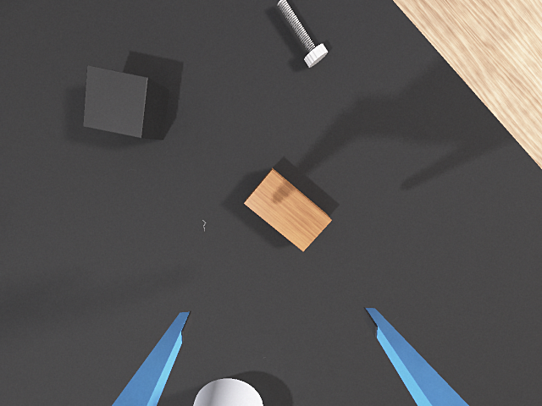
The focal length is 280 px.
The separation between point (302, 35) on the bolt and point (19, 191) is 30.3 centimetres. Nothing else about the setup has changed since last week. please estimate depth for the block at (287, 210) About 24.7 centimetres.
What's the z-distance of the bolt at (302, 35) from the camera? About 23.2 centimetres.
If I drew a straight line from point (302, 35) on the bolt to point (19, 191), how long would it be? 30.3 centimetres.
